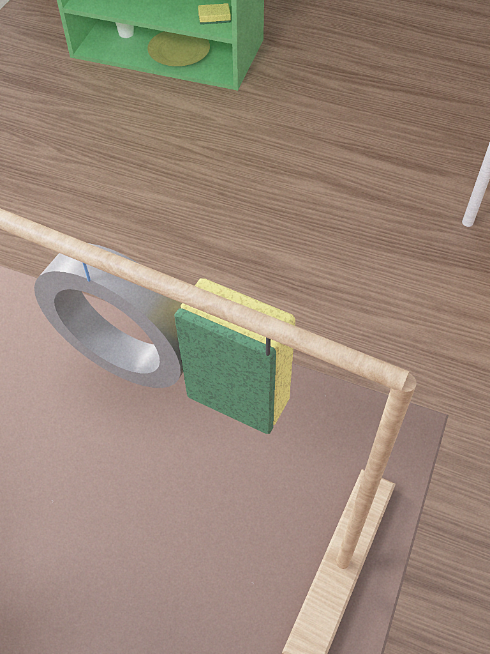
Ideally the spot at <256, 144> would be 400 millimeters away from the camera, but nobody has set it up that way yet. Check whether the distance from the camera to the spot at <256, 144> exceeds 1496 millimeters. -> yes
